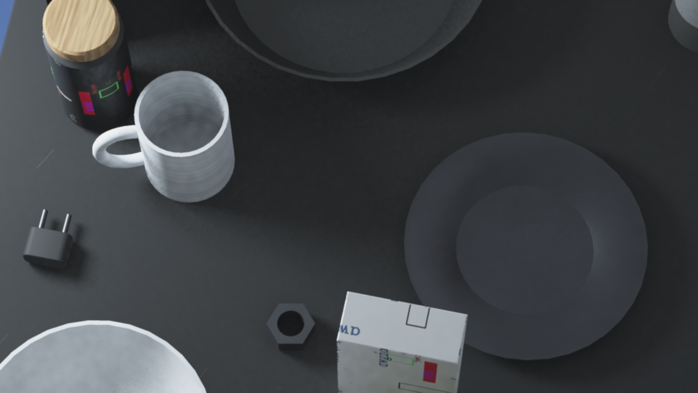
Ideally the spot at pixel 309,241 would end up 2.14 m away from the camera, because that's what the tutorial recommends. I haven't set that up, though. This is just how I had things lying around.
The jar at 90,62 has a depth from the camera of 1.67 m.
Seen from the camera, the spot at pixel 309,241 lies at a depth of 1.74 m.
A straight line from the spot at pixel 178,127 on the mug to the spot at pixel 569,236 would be 0.32 m long.
